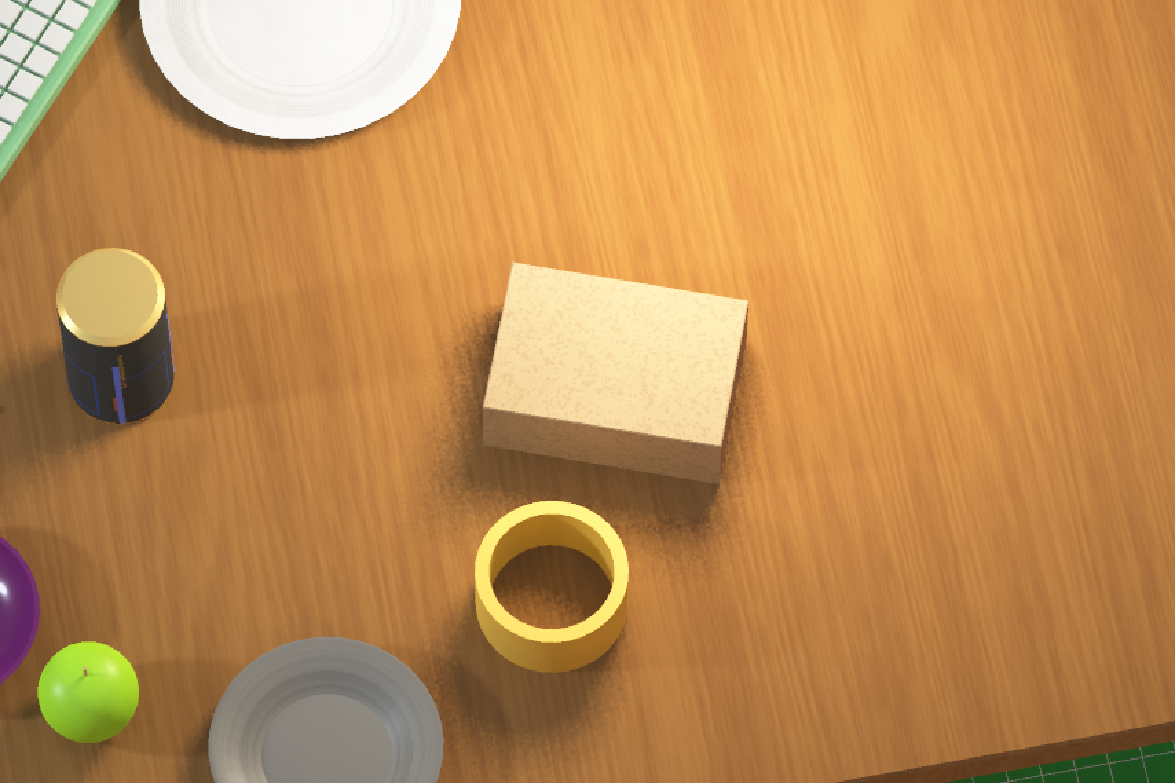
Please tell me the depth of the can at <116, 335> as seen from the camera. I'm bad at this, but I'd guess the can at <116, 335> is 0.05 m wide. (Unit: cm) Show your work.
Real size ≈ 6.5 cm
Edge pixels: (62, 343), (168, 328)
Size in the image = sqrt((168 - 62)^2 + (343 - 328)^2) = 107 px
Focal length ≈ 7140 px
Depth = focal length * real size / size in the image = 7140 * 6.5 / 107 = 433.7 cm
